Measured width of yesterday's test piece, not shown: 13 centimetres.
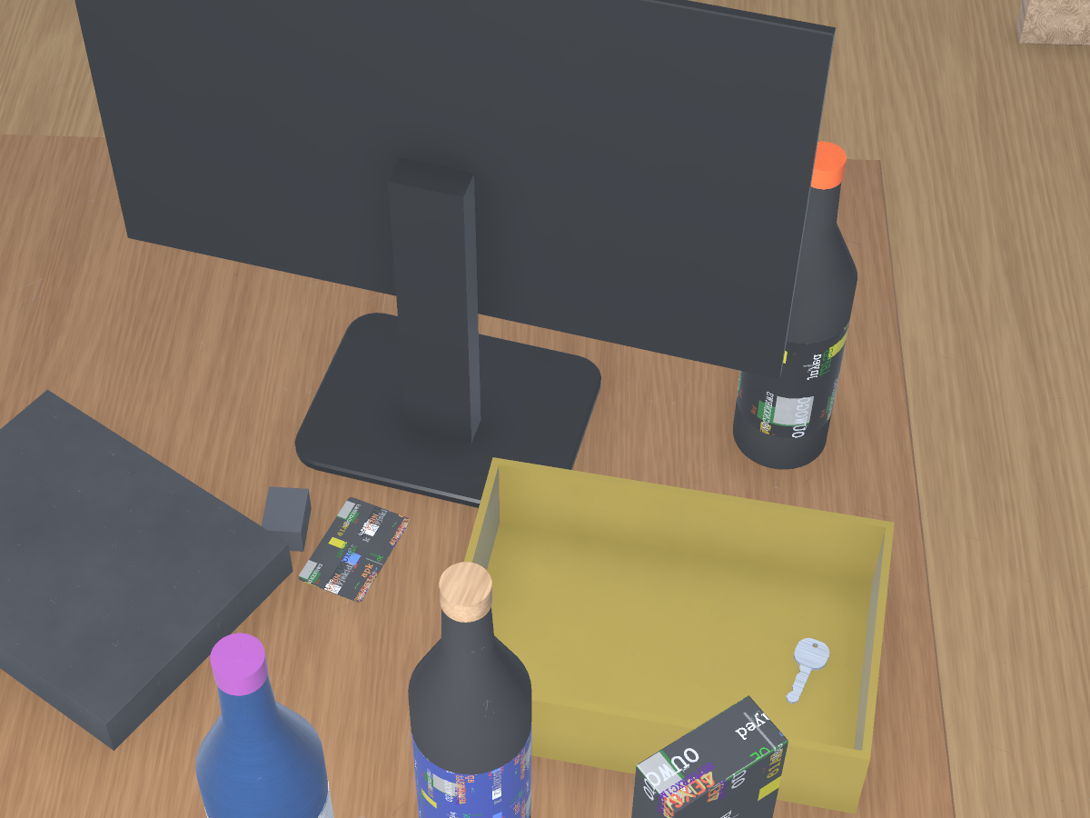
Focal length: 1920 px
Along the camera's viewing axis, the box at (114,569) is 141.2 centimetres out.
